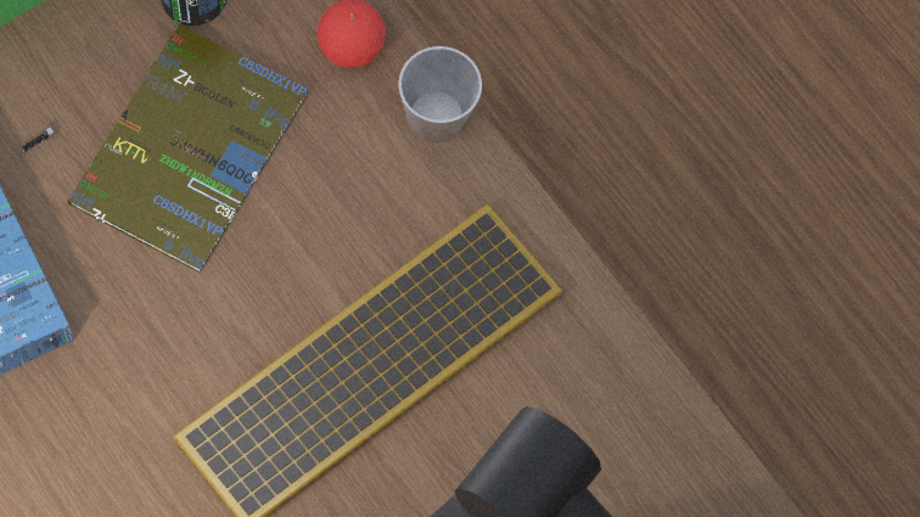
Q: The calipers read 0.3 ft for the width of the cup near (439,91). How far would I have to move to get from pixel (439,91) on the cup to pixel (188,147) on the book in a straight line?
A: 1 ft
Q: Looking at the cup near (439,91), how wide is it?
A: 0.3 ft wide.
